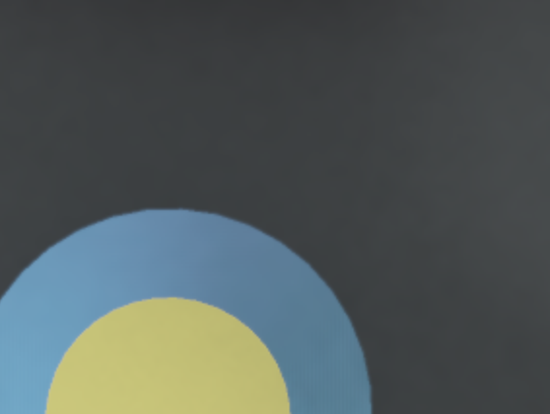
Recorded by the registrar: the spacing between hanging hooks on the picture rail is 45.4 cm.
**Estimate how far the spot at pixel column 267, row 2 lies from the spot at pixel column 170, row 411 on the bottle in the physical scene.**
roughly 16.2 cm

